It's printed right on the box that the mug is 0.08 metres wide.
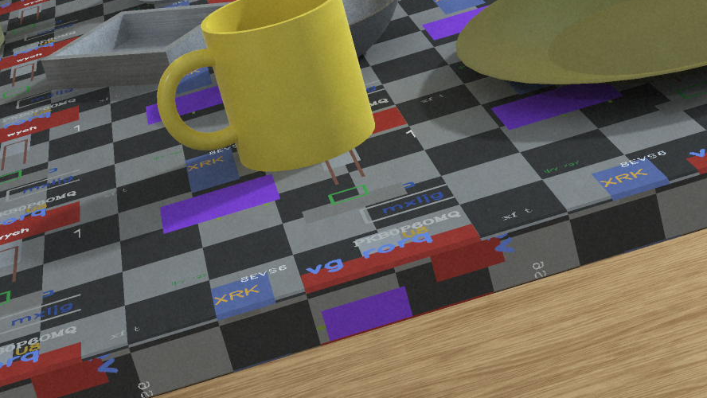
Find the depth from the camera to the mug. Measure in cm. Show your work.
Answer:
True size = 8.0 cm (as stated)
Edges: (159, 112), (356, 59)
Size in the image = √((356 − 159)² + (112 − 59)²) = 204 px
Focal length ≈ 1650 px
Depth = focal length × true size / size in the image = 1650 × 8.0 / 204 = 64.7 cm
